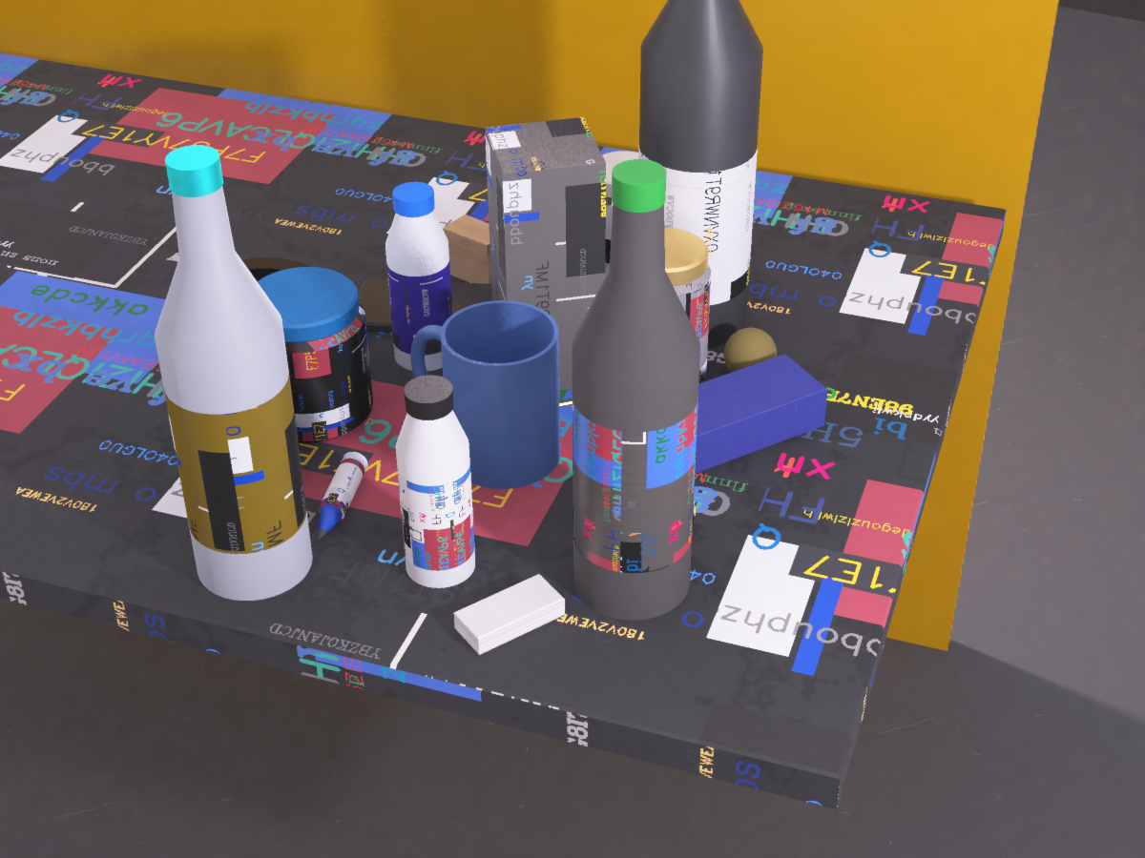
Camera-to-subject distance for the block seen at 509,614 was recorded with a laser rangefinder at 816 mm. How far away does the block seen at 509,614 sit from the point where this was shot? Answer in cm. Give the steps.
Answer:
Depth ≈ 81.6 cm (given)
Answer: 81.6 cm
